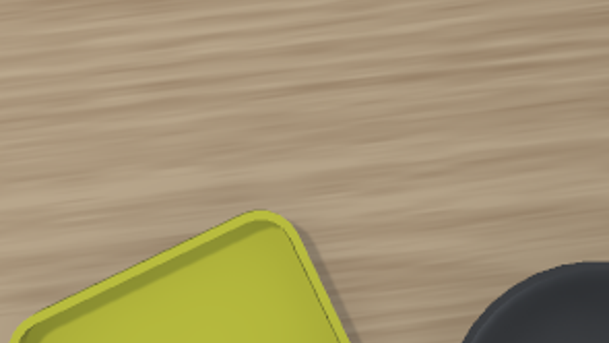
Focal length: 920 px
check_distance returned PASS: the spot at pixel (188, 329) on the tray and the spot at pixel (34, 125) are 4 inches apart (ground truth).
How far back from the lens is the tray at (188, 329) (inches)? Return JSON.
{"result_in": 14.2}

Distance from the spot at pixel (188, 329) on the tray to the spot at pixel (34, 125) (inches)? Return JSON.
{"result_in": 4}

